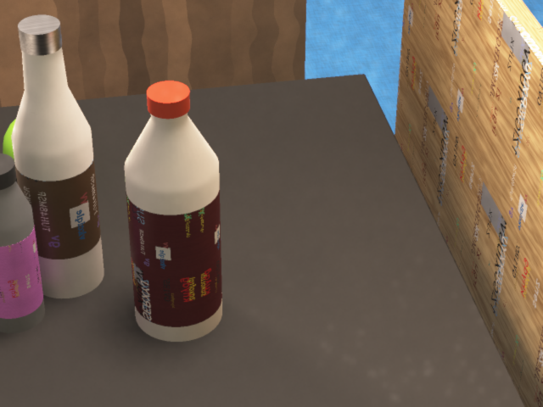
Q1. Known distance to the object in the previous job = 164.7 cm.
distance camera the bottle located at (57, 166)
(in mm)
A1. 970

